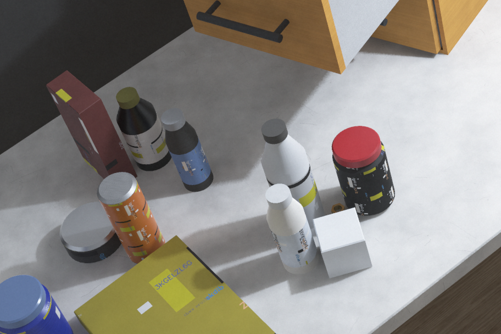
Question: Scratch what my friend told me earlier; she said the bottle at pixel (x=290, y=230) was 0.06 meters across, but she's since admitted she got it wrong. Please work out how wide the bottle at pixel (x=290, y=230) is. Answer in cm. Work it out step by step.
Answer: Distance ~ 141.0 cm
Edges: (272, 235), (307, 222)
Apparent span = sqrt((307 - 272)**2 + (235 - 222)**2) = 37 px
Focal length ~ 1160 px
Actual span = distance * apparent span / focal length = 141.0 * 37 / 1160 = 4.5 cm
